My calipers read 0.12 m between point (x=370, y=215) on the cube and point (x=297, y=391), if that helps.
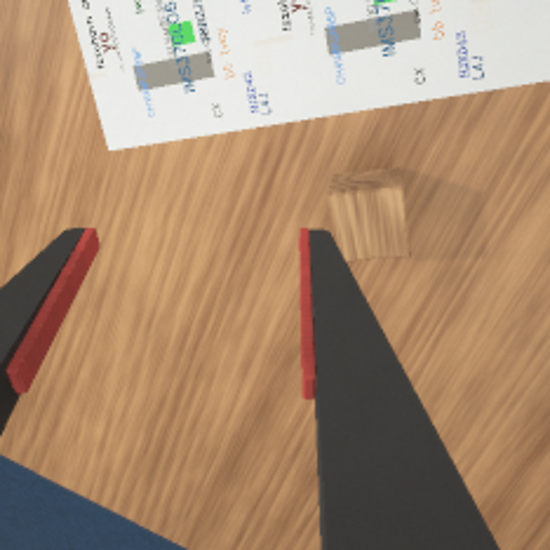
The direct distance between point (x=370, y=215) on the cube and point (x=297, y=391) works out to 0.12 m.
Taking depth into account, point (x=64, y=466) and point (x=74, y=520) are 1.549 m apart.
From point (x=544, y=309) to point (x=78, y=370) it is 0.246 m.
